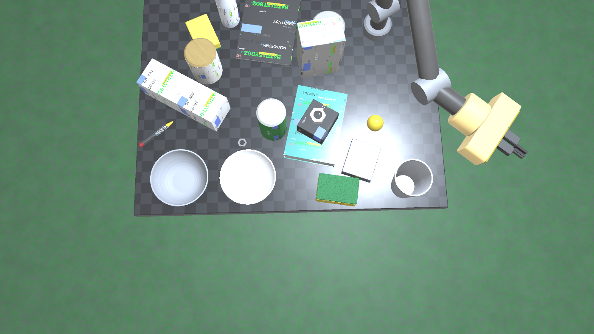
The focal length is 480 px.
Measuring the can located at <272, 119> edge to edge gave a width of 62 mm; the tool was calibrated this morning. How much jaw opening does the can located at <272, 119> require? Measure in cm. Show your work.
Actual span ≈ 6.2 cm (from the question)
There's nothing to calculate: the width is 6.2 cm.
